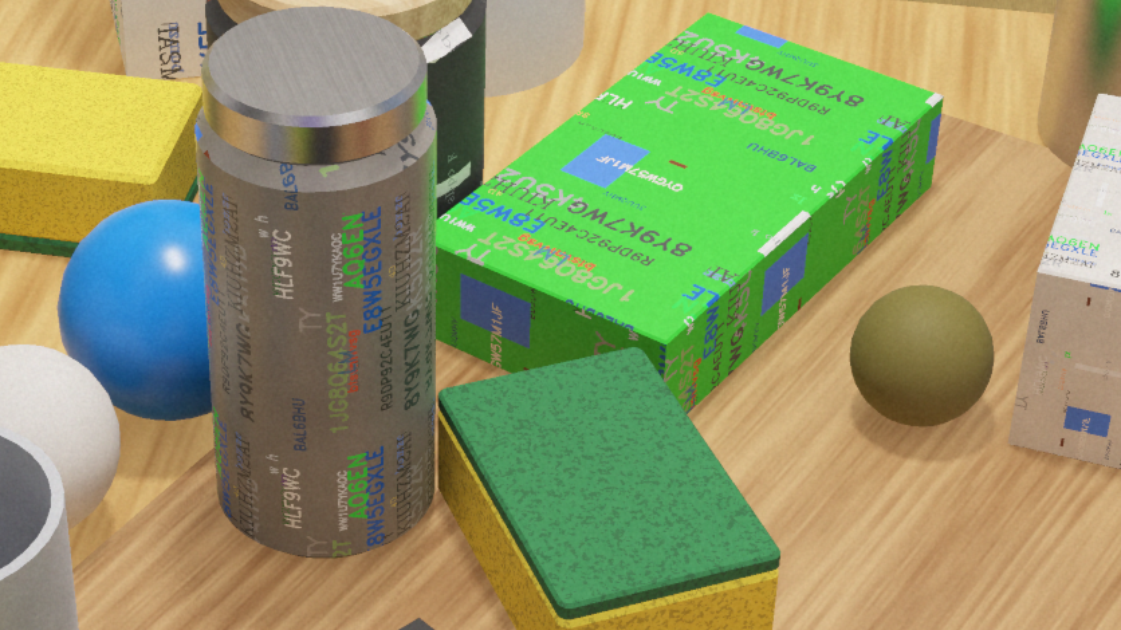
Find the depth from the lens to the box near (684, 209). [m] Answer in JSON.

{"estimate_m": 0.846}

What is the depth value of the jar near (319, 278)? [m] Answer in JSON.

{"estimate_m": 0.706}

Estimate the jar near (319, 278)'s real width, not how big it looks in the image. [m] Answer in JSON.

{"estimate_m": 0.062}

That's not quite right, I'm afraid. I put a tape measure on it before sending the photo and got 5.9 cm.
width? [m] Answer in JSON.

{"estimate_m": 0.059}

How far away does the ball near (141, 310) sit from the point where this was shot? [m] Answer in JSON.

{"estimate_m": 0.74}

